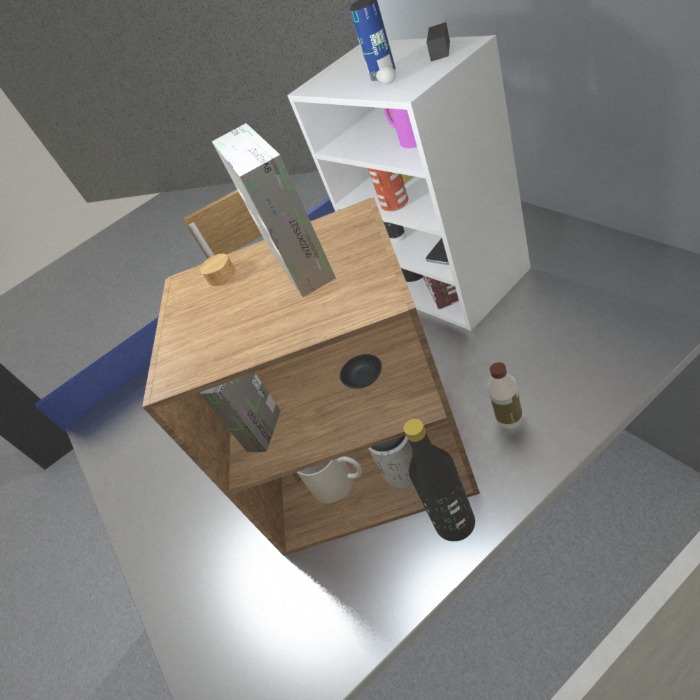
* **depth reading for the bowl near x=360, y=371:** 40 inches
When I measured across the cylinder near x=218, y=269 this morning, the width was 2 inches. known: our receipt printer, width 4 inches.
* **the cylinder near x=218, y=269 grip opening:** 2 inches
